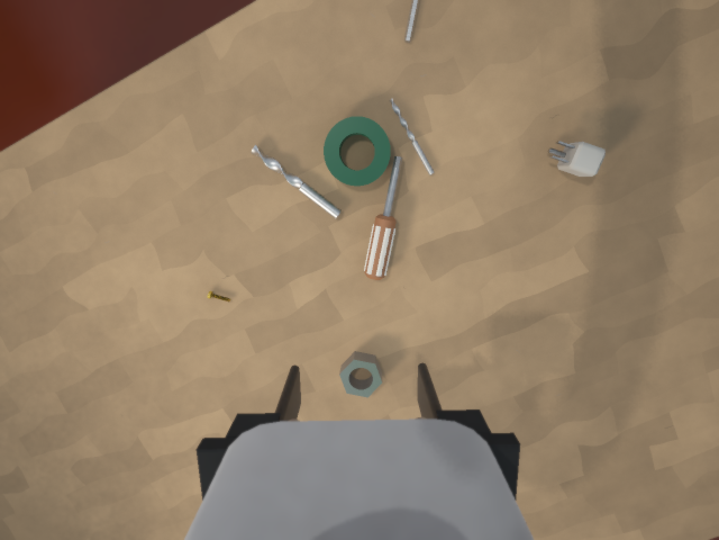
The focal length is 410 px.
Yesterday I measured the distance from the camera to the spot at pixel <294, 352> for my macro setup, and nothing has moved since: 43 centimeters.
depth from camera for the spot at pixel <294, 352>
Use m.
0.43
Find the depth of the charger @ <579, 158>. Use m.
0.344
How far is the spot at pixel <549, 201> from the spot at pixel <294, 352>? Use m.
0.292
